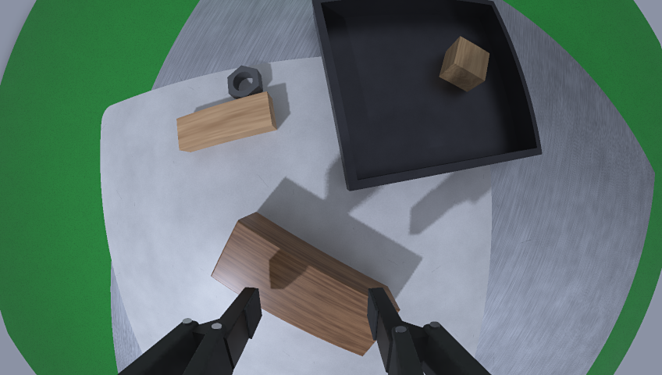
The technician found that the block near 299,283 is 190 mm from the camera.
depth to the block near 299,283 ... 190 mm
